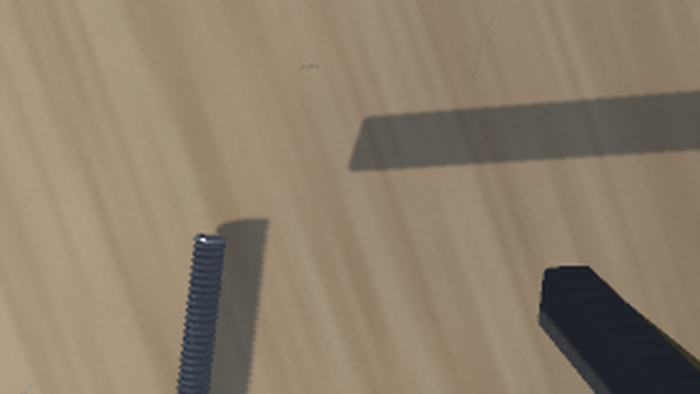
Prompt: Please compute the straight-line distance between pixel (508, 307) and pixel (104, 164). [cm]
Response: 7.9 cm.

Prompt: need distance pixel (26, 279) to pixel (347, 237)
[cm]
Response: 5.8 cm.

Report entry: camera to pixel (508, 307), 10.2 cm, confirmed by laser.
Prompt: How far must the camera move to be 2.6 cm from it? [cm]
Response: 7.6 cm.

